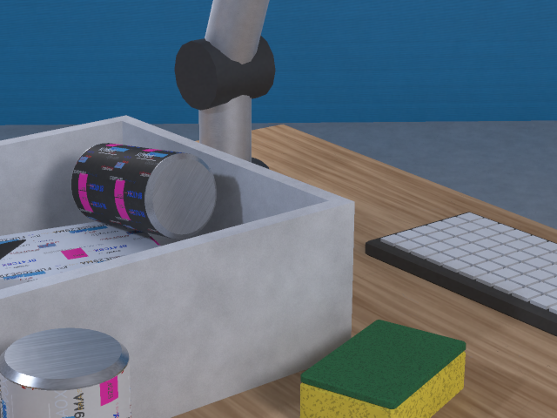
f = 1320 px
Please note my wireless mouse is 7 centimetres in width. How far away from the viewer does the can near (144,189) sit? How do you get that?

Physical span ≈ 6.5 cm
Edges: (136, 230), (150, 148)
Span in pixels = √((150 − 136)² + (230 − 148)²) = 83 px
Distance from the camera = focal length × physical span ÷ span in pixels = 1320 × 6.5 ÷ 83 = 103.4 cm
